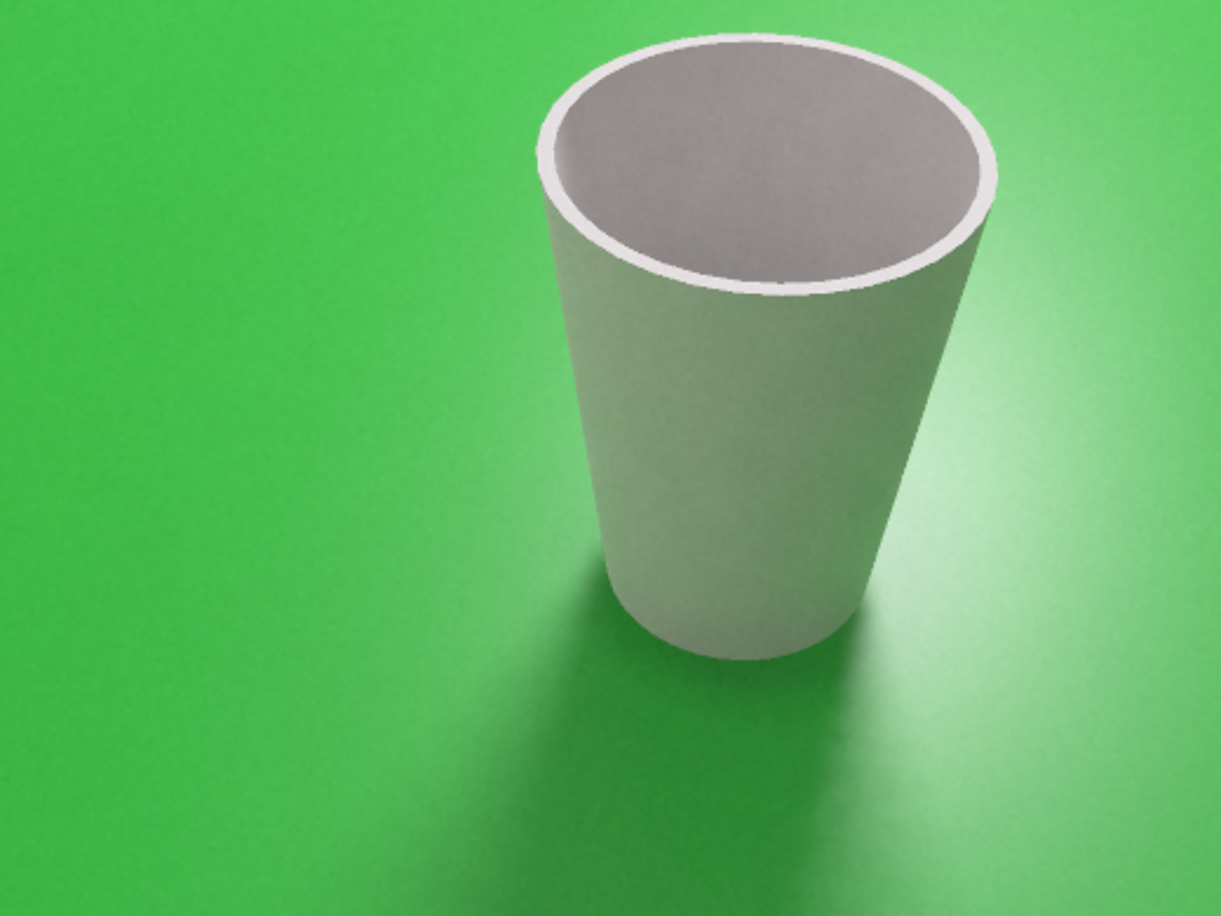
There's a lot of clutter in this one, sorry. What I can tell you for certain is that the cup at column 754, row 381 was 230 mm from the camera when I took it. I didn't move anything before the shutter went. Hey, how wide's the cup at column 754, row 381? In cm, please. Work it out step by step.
Depth = 23.0 cm, as given
Edge pixels: (558, 279), (926, 400)
Size in pixels = √((926 - 558)² + (400 - 279)²) = 387 px
Focal length ≈ 1740 px
True size = depth × size in pixels / focal length = 23.0 × 387 / 1740 = 5.1 cm
